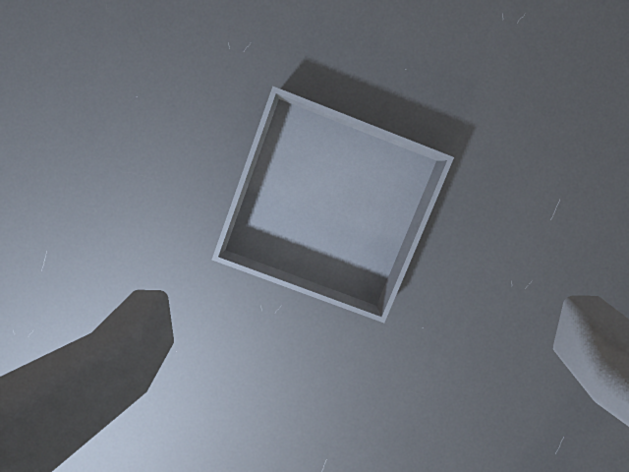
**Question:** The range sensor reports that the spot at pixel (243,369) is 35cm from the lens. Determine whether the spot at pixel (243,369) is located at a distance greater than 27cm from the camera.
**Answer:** yes

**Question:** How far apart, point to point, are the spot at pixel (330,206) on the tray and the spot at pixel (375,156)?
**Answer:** 5cm

